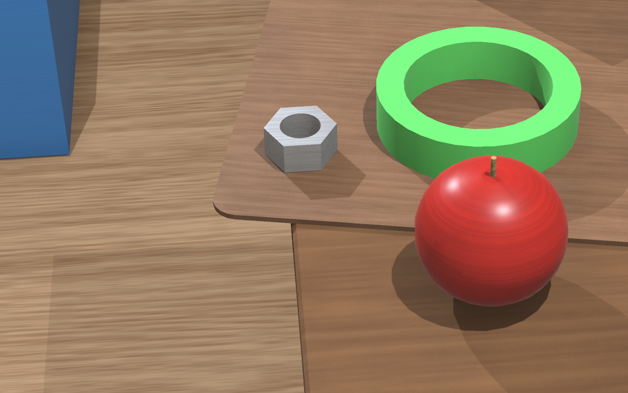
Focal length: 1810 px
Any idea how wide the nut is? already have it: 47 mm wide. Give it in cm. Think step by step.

Physical span = 4.7 cm (from the question)
Answer: 4.7 cm
